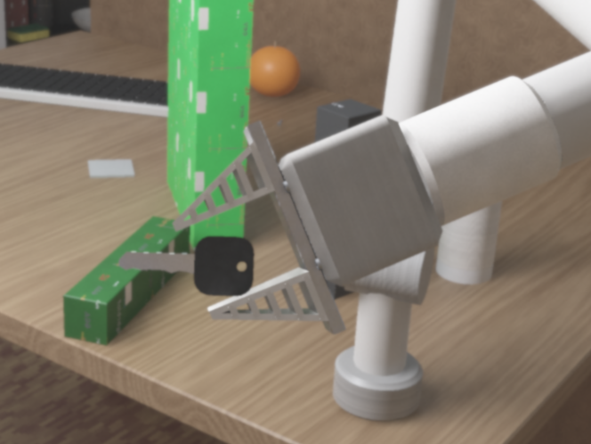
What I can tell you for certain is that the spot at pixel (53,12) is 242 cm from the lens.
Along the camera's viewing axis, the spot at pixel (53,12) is 242 cm out.
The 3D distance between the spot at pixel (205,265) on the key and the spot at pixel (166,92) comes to 91 cm.
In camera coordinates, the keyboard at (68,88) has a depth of 123 cm.
